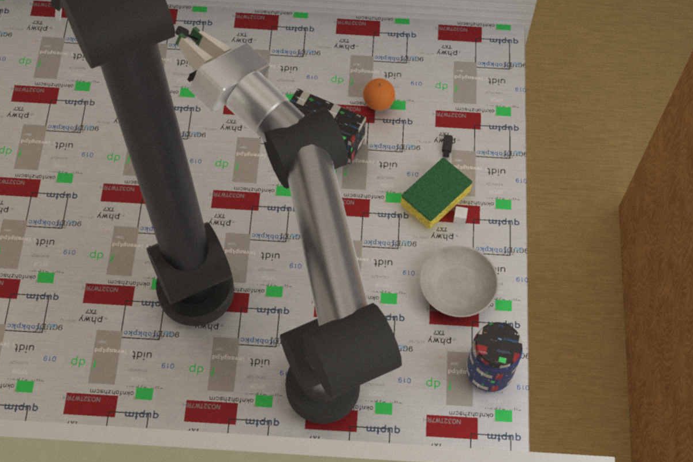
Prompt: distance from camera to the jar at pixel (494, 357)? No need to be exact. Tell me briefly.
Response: About 186 cm.

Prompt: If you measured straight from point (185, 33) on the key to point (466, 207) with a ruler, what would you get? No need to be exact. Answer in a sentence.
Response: I get 61 cm.

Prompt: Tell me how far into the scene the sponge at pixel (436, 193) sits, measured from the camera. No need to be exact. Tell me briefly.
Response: Roughly 209 cm.

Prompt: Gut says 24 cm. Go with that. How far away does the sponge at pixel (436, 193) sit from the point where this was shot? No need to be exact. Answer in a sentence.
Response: It's roughly 209 cm from the lens.

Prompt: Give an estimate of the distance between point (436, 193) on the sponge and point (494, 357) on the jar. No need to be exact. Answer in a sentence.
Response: They're about 36 cm apart.

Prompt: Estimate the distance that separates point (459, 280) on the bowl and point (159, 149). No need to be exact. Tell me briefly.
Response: 66 cm or so.

